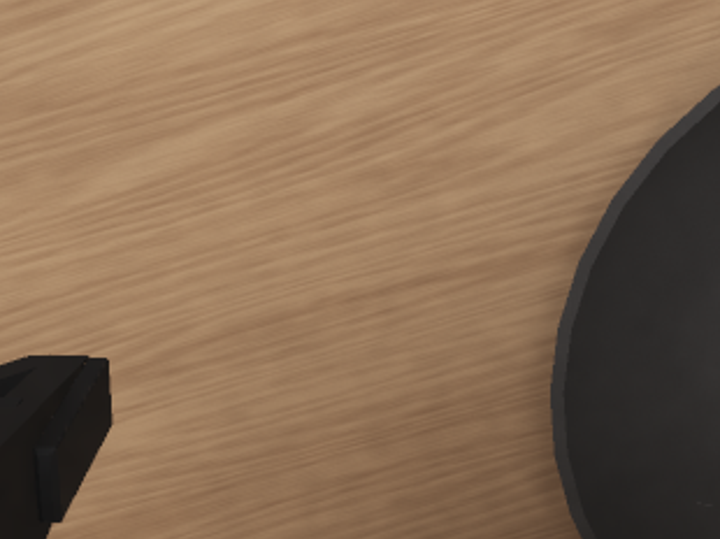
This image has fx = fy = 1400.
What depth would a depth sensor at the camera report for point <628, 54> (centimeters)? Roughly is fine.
32 centimetres.

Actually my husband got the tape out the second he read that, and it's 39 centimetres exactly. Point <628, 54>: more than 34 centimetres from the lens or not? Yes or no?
Yes.

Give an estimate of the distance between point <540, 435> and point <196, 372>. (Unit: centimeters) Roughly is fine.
11 centimetres.

